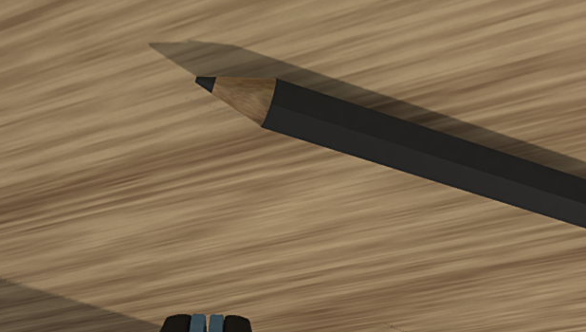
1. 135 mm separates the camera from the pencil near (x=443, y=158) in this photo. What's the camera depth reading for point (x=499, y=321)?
~195 mm.
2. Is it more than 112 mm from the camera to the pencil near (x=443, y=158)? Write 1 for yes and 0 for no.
1
